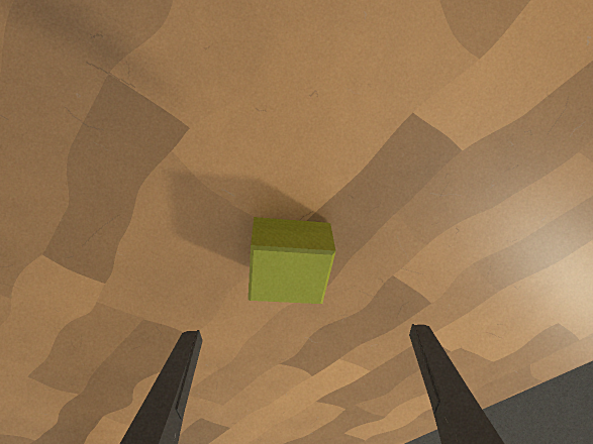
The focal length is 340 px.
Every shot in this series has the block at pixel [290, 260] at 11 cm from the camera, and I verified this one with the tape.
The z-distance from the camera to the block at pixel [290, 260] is 11 cm.
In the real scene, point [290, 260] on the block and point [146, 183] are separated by 5 cm, point to point.
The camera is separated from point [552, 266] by 14 cm.
